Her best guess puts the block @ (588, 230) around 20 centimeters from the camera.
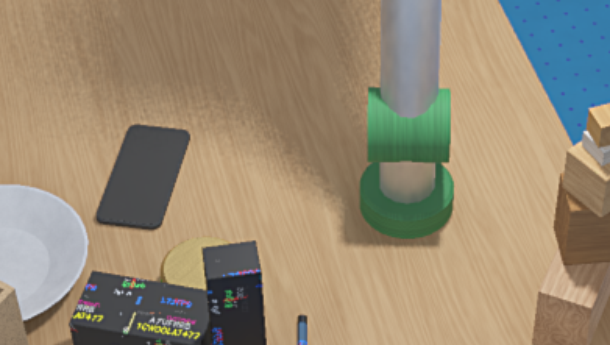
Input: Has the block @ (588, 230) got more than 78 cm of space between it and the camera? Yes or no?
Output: yes
